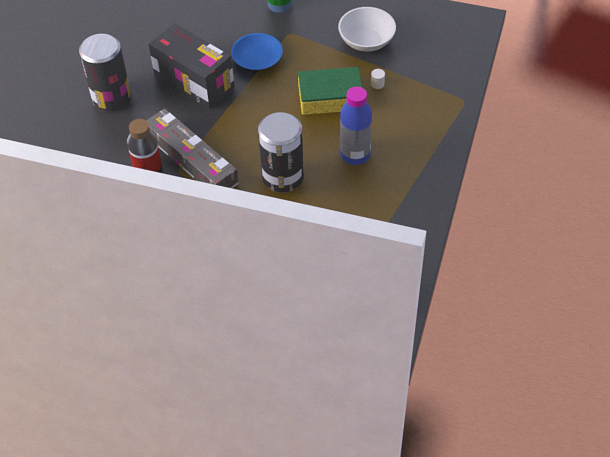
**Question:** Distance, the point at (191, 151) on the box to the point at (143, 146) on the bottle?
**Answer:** ~0.3 ft

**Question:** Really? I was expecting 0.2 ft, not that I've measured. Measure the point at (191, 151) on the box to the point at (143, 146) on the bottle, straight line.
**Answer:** ~0.3 ft

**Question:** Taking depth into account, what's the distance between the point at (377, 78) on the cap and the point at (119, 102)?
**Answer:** ~1.4 ft

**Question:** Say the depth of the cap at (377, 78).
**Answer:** ~6 ft

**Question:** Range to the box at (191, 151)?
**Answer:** ~5.6 ft

